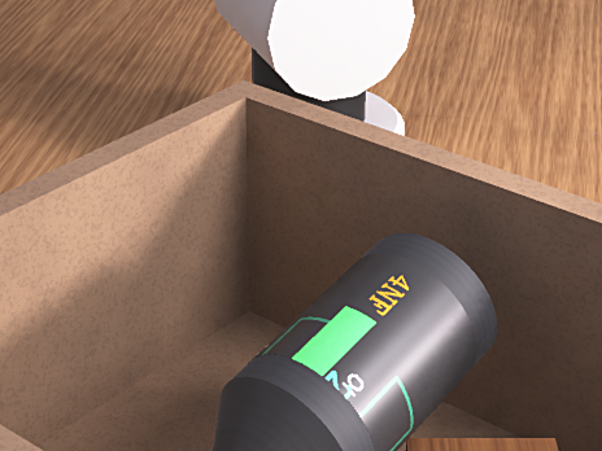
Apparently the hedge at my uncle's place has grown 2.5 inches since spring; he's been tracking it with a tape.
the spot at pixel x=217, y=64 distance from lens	39 inches.
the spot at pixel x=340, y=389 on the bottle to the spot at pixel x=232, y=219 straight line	7 inches.
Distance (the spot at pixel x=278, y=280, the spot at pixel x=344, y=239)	2 inches.
